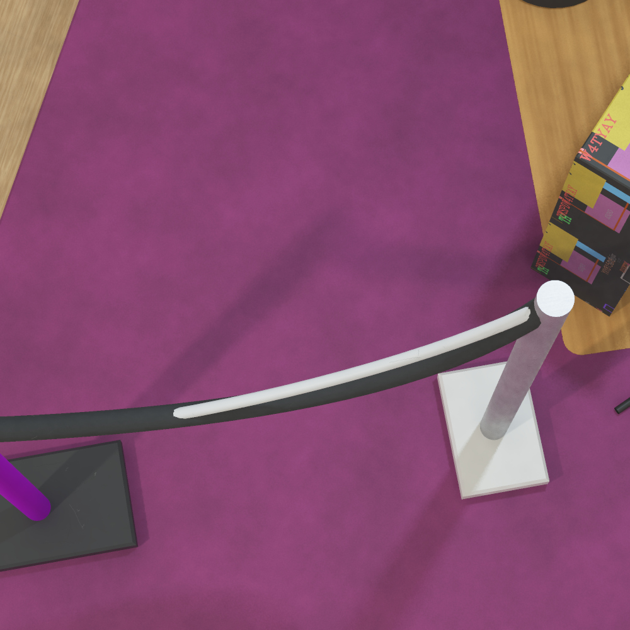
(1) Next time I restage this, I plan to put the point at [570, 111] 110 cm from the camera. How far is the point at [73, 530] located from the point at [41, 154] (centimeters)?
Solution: 26.2 cm
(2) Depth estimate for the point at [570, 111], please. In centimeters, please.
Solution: 122.4 cm
